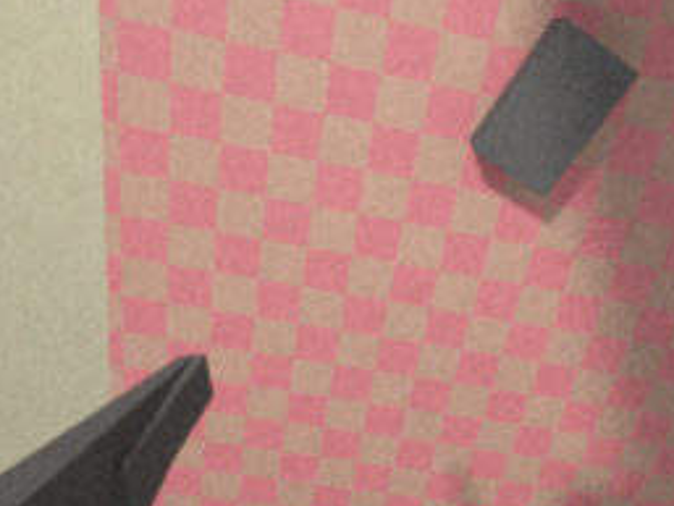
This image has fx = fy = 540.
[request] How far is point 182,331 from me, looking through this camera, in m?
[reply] 0.327 m
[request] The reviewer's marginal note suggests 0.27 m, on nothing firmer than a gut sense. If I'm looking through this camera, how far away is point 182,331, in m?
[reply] 0.327 m
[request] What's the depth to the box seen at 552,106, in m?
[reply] 0.222 m
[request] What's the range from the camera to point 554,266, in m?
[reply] 0.277 m
